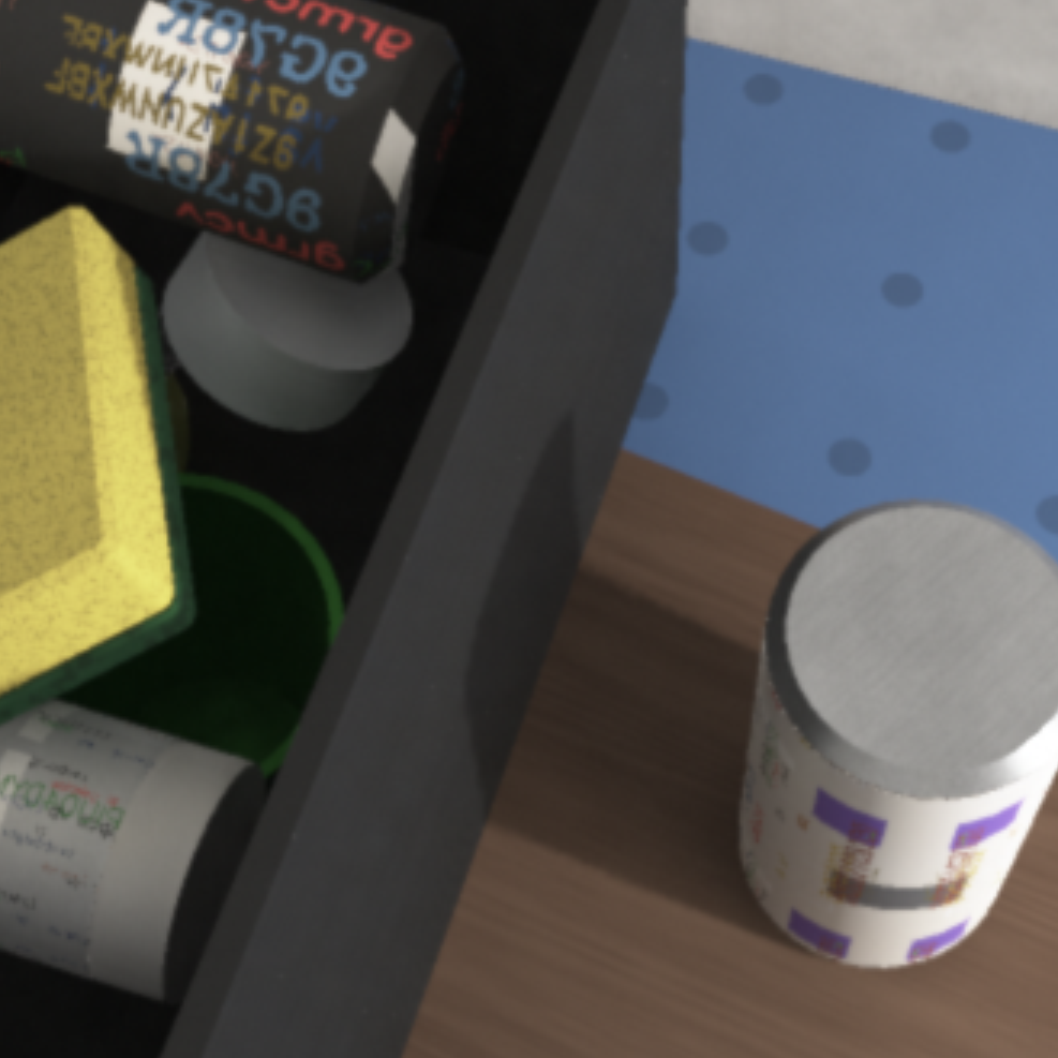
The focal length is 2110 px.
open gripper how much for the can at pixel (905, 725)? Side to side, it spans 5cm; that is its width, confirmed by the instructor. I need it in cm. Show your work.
Physical size ~ 5.0 cm (given)
Answer: 5.0 cm
